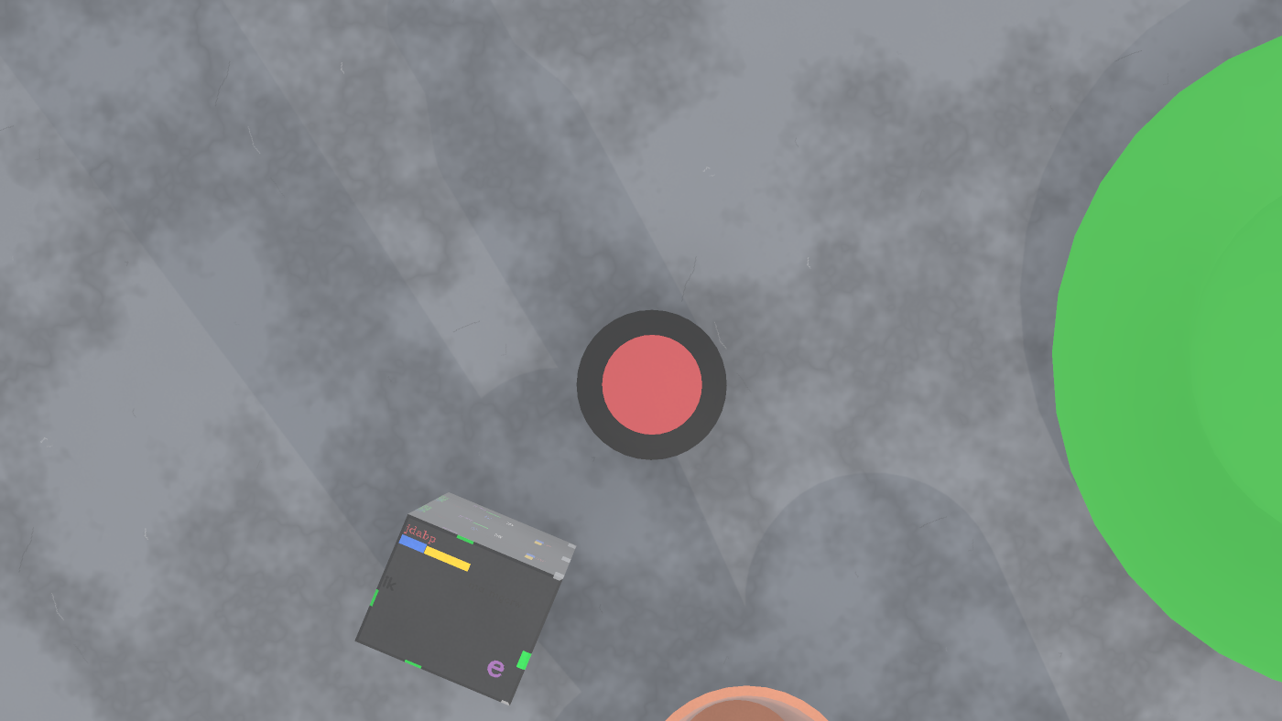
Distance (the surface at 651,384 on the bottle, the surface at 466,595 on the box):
111 millimeters.
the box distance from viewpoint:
861 millimeters.
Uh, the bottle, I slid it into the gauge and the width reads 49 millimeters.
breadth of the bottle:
49 millimeters.
